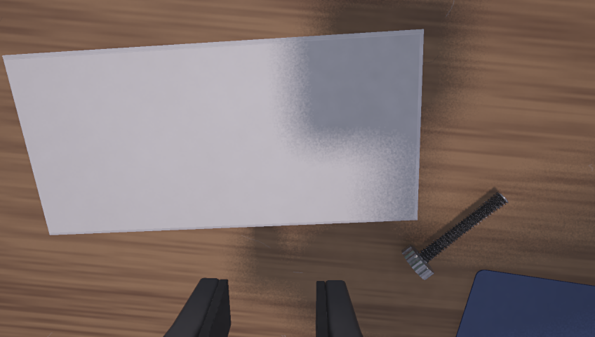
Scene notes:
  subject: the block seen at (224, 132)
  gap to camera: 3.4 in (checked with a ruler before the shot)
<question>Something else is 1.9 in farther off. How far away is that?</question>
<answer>5.3 in</answer>
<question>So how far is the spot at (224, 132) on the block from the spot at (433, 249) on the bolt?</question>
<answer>3.4 in</answer>
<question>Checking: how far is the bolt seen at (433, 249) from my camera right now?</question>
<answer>5.2 in</answer>
